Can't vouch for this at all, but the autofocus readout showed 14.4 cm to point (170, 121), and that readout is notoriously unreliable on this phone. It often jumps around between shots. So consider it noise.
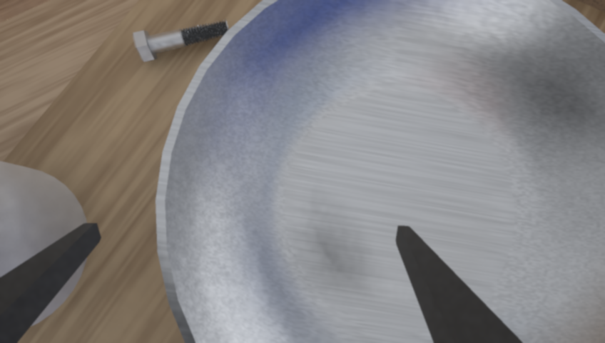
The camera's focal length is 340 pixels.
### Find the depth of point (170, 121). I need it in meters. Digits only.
0.158

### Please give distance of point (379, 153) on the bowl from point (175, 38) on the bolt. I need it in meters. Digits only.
0.105

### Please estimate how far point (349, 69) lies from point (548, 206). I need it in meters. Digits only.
0.106

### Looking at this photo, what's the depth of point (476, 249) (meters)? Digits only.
0.152

